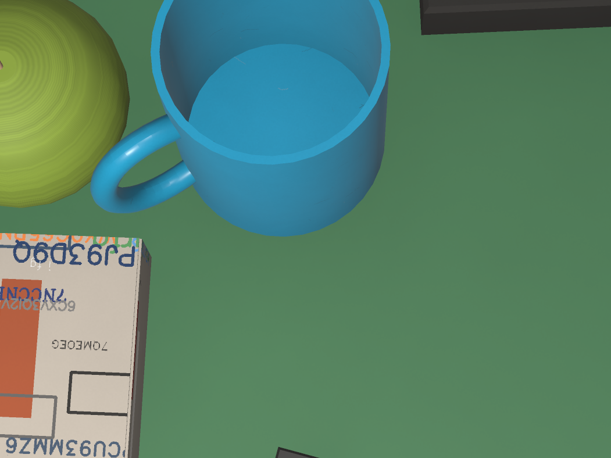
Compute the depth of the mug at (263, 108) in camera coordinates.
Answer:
About 27.9 inches.
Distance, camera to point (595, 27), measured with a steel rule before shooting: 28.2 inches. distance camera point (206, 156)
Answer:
The depth is 24.1 inches.
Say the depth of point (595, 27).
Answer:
It's 28.2 inches away.
